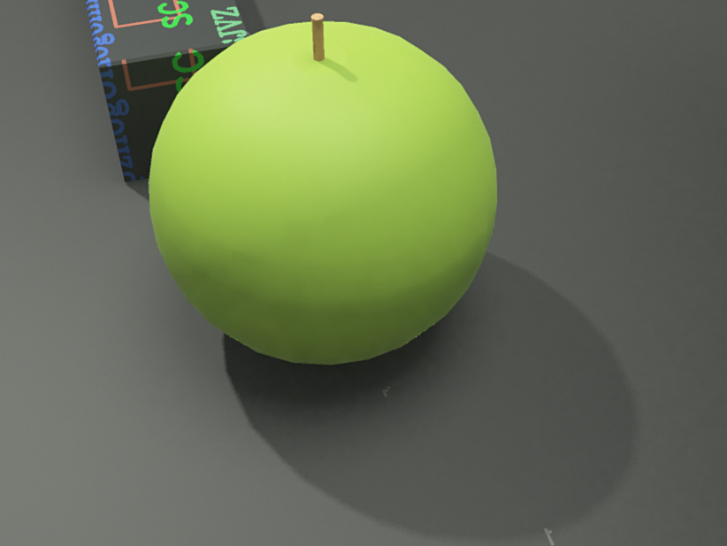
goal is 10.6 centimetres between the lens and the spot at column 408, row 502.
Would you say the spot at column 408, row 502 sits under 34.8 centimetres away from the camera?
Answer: yes
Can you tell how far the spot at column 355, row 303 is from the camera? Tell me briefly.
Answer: Roughly 21 centimetres.
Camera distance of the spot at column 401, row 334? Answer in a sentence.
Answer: The camera is 22.5 centimetres from the spot at column 401, row 334.
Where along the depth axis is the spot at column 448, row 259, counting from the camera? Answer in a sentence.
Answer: The spot at column 448, row 259 sits about 21.5 centimetres away.
